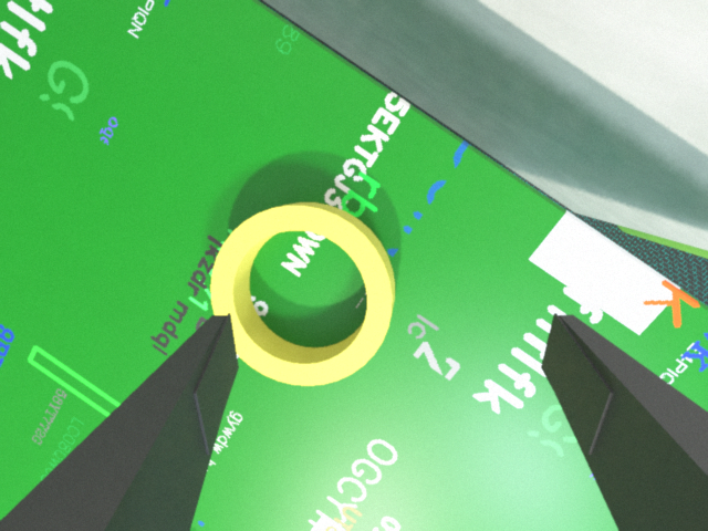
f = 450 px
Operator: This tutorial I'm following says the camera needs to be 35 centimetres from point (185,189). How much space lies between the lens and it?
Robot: around 26.8 centimetres
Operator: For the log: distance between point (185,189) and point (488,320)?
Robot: around 19.4 centimetres
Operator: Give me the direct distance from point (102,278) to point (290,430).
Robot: around 15.6 centimetres
